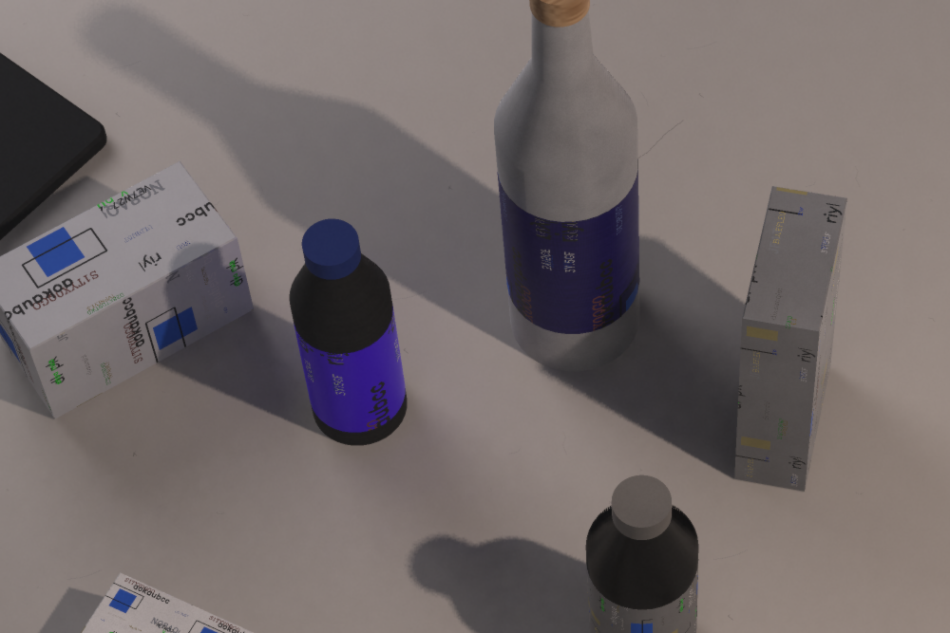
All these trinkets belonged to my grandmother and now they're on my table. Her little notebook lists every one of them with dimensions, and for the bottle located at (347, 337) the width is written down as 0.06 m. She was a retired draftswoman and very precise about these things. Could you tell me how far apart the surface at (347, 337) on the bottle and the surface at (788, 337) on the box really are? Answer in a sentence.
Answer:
It comes to 0.27 m.
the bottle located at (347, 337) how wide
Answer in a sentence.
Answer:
I'll go with the given 0.06 m.
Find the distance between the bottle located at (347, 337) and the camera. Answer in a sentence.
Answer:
It's 1.64 m away.
